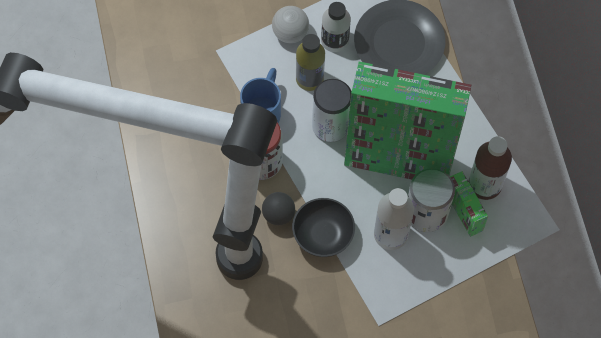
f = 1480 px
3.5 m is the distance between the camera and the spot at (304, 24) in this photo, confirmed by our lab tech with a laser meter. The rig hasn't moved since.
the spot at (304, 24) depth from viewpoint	3.5 m
